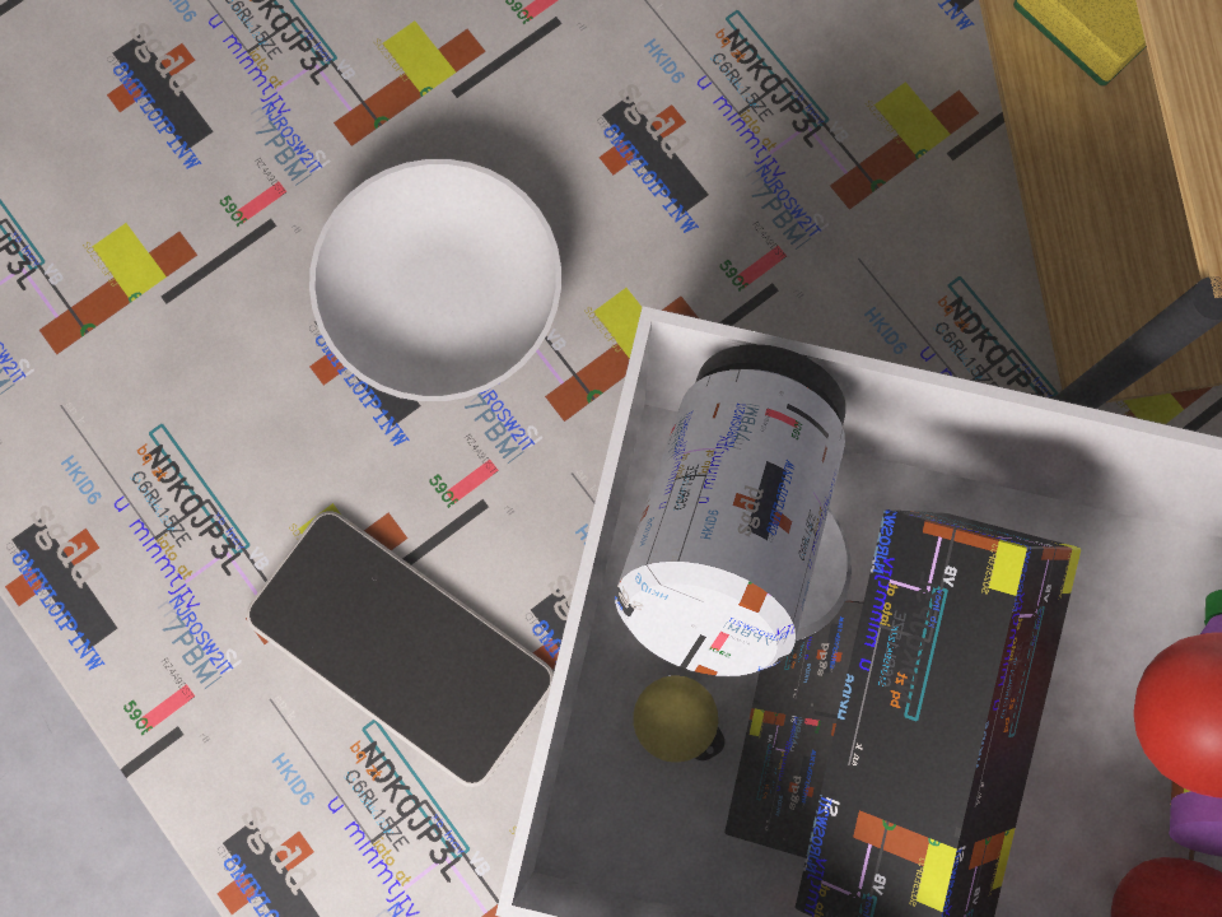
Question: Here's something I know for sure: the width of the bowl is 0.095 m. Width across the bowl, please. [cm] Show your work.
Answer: Actual size: about 9.5 cm (from the question)
So the width is 9.5 cm.
